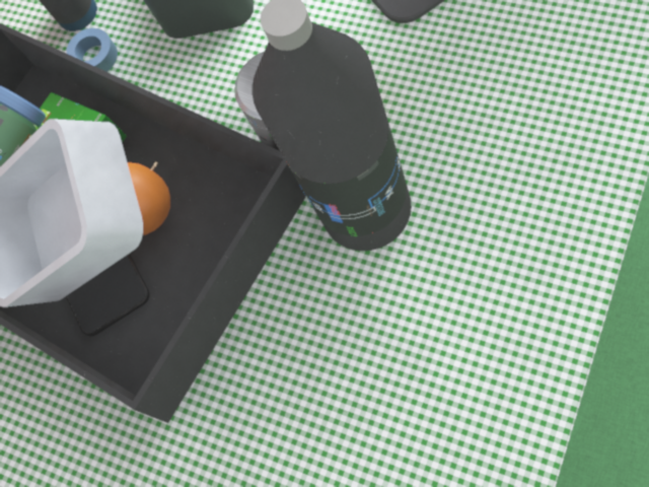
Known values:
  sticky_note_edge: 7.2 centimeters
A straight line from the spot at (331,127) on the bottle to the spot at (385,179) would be 12.2 centimeters long.
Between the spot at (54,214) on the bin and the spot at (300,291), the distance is 24.1 centimeters.
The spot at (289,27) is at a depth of 51.3 centimeters.
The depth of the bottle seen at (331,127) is 57 centimeters.
